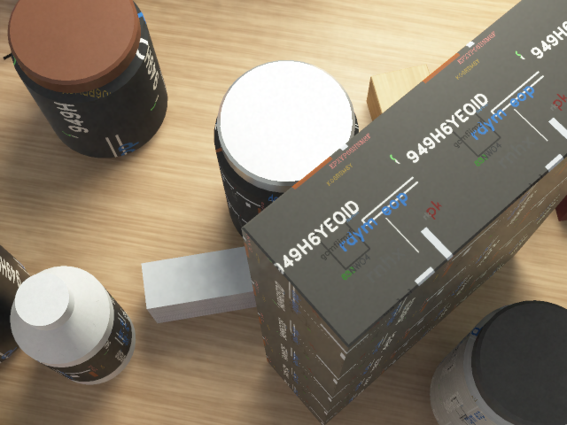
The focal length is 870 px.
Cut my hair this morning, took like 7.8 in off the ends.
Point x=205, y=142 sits 26 in from the camera.
